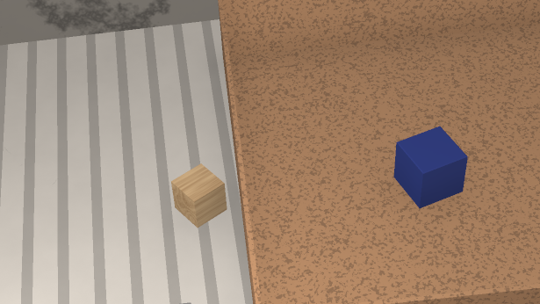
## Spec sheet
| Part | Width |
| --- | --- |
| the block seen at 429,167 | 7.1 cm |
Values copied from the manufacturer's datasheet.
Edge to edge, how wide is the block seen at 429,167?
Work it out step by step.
Actual size ≈ 7.1 cm (as stated)
No estimate is needed, so the answer is 7.1 cm.
